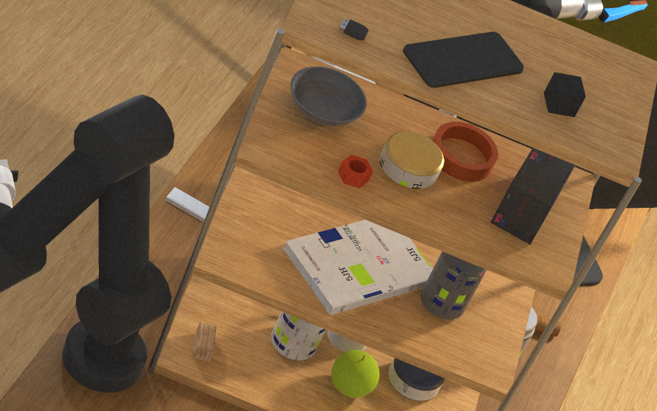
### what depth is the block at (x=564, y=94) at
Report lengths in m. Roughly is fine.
Its depth is about 2.5 m.

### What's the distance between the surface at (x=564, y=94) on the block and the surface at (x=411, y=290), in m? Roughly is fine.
Looks like 0.5 m.

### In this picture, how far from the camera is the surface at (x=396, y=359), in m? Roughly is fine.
The camera is 3 m from the surface at (x=396, y=359).

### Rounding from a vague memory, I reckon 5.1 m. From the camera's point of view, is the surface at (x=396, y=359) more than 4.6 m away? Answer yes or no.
No

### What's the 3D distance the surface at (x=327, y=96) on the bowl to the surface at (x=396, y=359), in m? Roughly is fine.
It's about 0.5 m.

